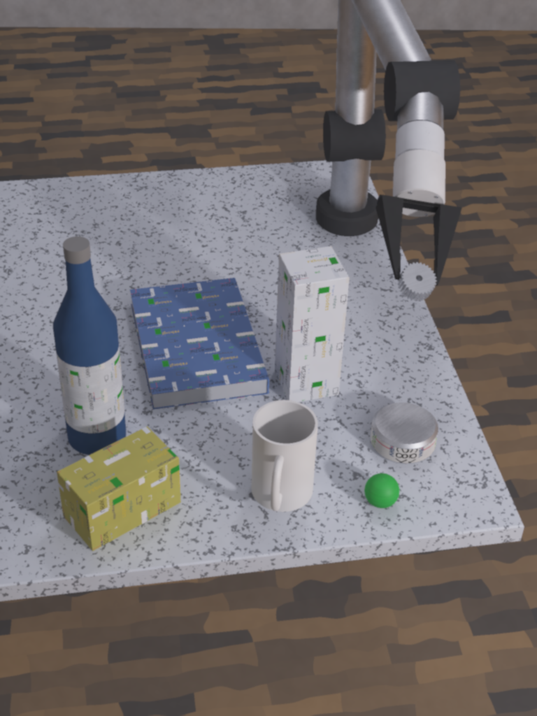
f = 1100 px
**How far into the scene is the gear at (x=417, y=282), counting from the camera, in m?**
about 1.34 metres

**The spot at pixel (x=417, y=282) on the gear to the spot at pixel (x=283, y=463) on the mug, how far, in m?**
about 0.28 metres

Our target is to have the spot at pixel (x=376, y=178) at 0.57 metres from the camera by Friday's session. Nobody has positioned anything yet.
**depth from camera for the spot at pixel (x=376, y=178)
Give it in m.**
about 3.39 metres

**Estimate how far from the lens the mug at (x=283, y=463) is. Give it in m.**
about 1.28 metres

